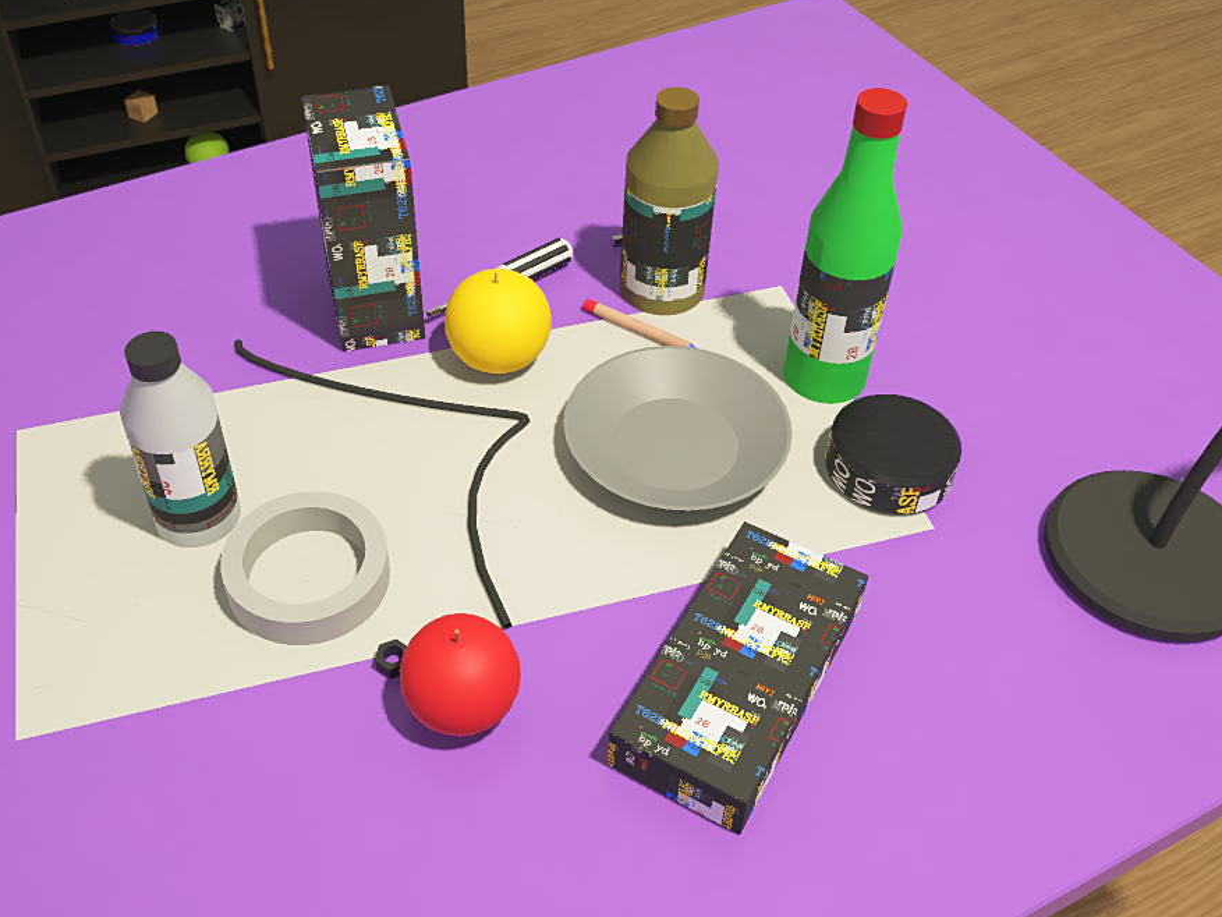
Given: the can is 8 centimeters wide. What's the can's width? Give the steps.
Actual span ≈ 8.0 cm (your figure)
No estimate is needed, so the answer is 8.0 cm.
